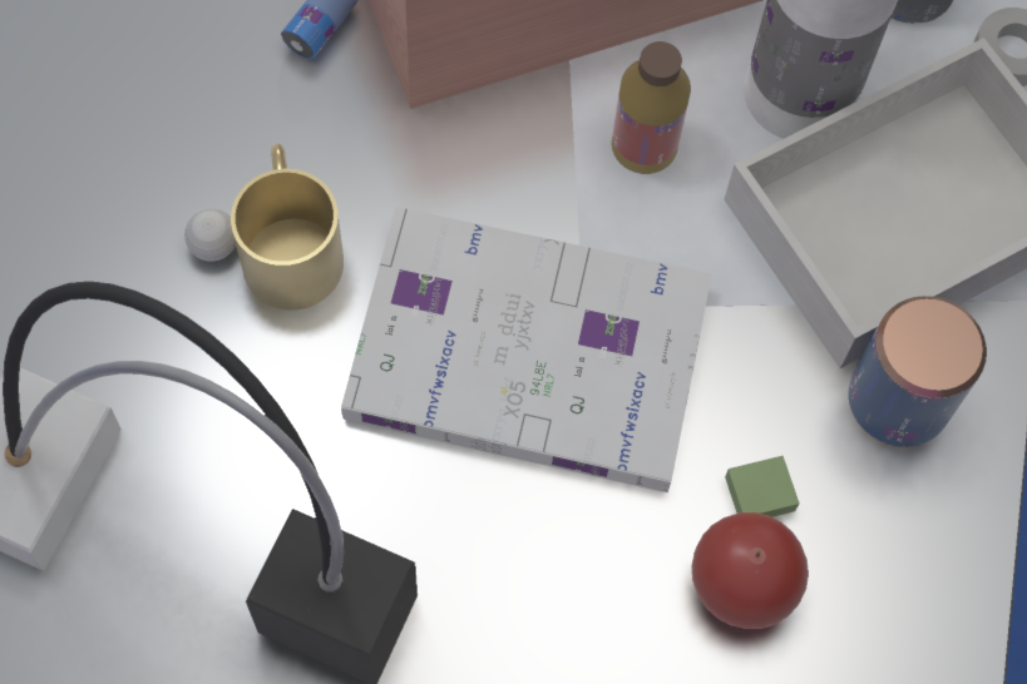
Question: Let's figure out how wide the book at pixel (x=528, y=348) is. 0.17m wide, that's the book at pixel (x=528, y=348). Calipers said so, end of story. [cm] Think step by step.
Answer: Real span ≈ 17.0 cm (as stated)
No estimate is needed, so the answer is 17.0 cm.
